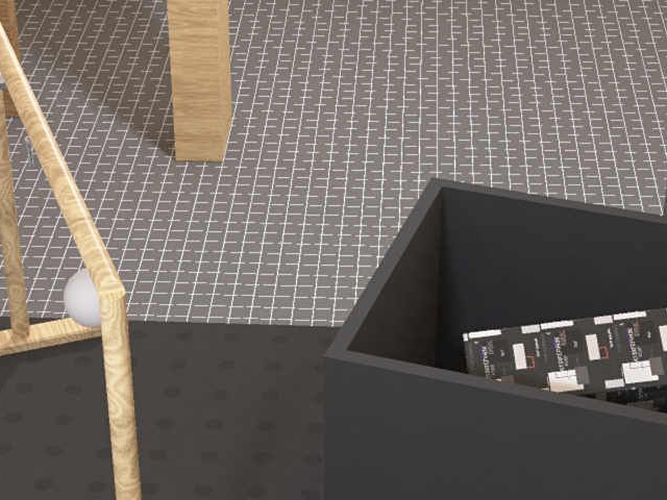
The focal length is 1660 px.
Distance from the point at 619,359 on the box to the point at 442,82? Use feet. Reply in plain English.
Estimated: 9.9 feet.
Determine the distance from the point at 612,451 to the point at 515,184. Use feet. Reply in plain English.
roughly 8.7 feet
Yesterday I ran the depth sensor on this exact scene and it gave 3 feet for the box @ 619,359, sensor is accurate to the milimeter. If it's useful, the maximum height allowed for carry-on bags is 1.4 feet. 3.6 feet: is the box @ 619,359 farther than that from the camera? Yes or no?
No.
